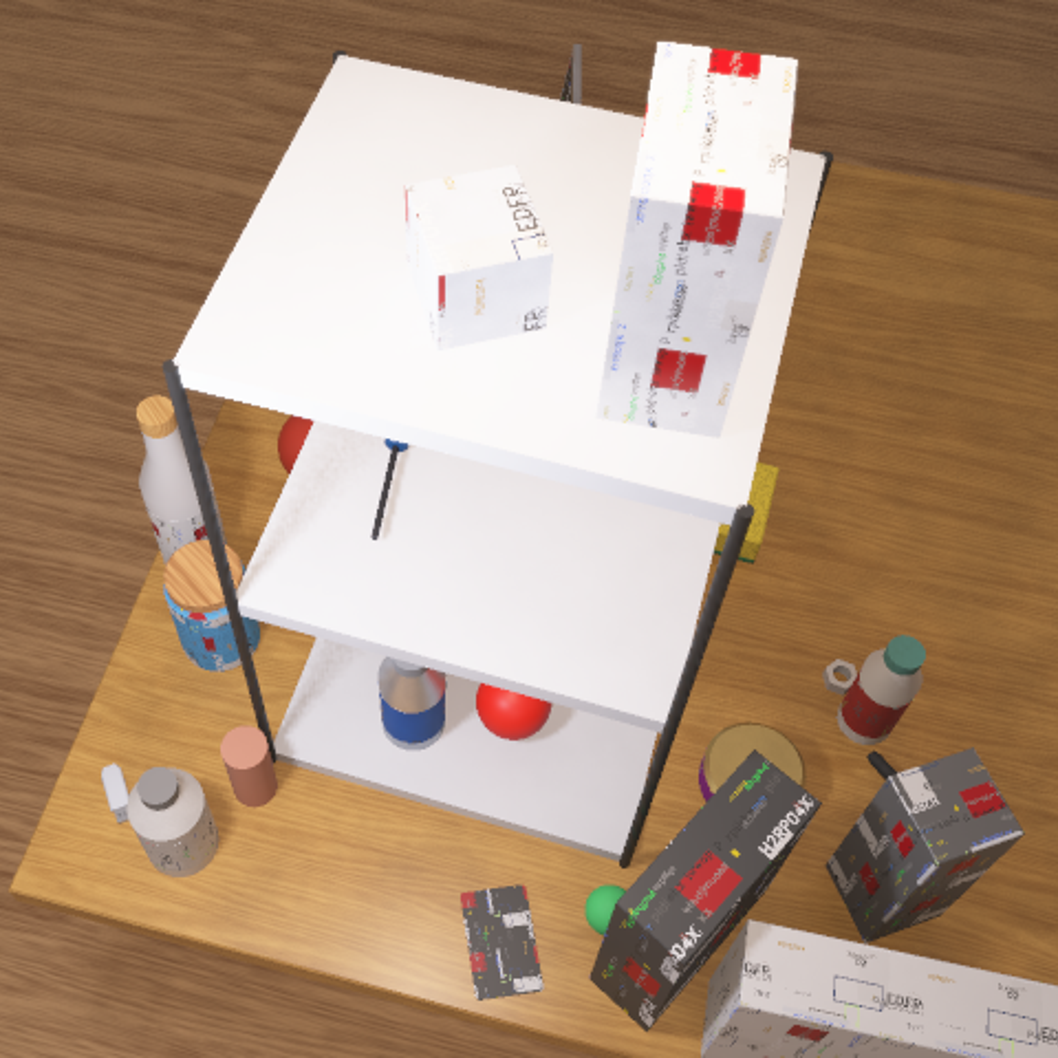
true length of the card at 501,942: 8.4 cm.
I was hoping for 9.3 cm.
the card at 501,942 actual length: 8.4 cm.
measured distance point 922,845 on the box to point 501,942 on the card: 33.8 cm.
